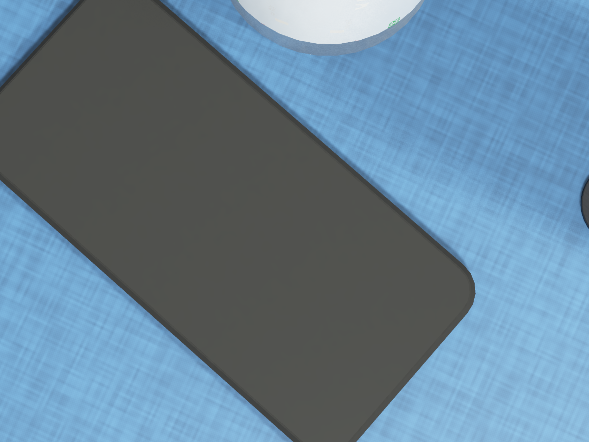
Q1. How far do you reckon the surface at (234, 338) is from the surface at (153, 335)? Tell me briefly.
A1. Close to 2.6 cm.

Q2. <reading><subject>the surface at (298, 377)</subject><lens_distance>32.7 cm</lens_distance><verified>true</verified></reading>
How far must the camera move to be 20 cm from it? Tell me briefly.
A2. It works out to 12.7 cm.

